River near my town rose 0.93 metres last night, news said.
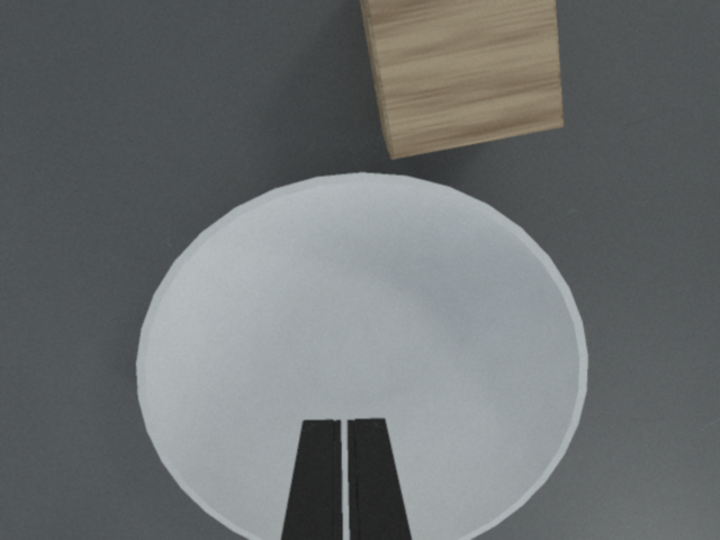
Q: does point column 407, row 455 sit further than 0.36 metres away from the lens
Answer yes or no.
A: No.
